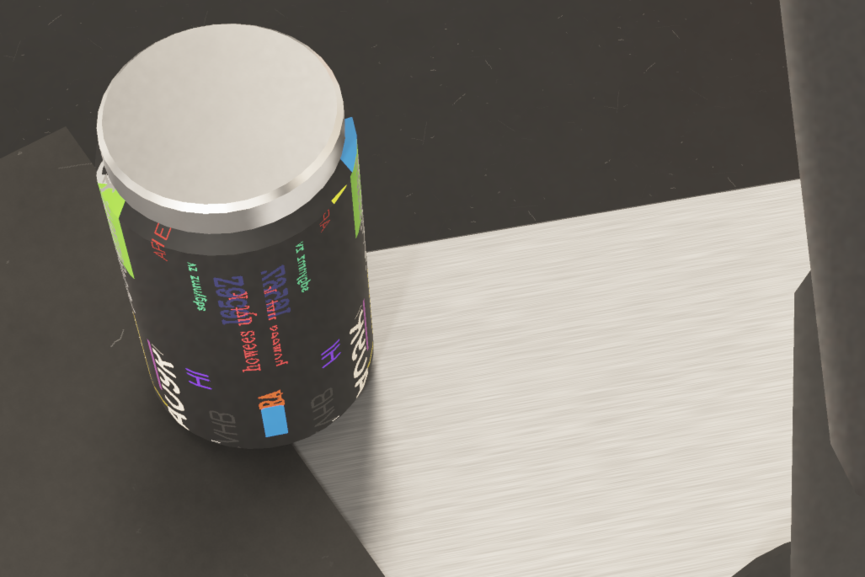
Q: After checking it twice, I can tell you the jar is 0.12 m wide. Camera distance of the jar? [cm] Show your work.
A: Actual size = 12.0 cm, as given
Edge pixels: (115, 246), (363, 226)
Size in pixels = √((363 − 115)² + (246 − 226)²) = 249 px
Focal length ≈ 1810 px
Depth = focal length × actual size ÷ size in pixels = 1810 × 12.0 ÷ 249 = 87.2 cm
